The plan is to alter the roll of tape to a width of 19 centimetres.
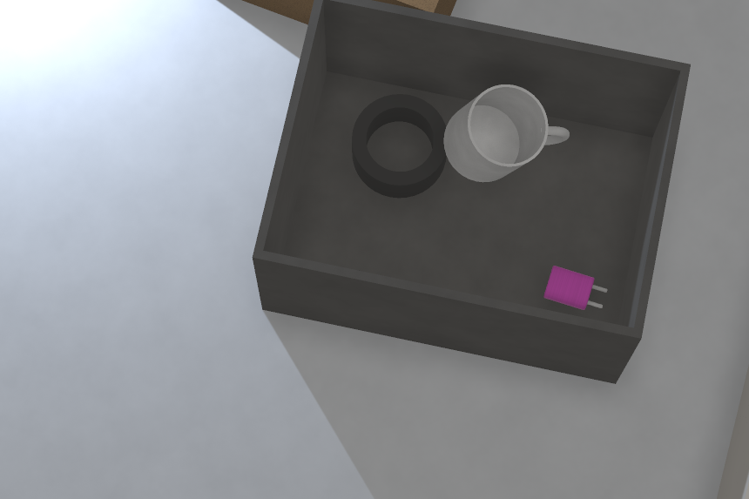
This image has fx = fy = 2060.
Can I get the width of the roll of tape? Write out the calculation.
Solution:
Depth: about 229.6 cm
Edge pixels: (352, 145), (443, 145)
Size in pixels = 443 - 352 = 91 px
Real size = depth * size in pixels / focal length = 229.6 * 91 / 2060 = 10.1 cm
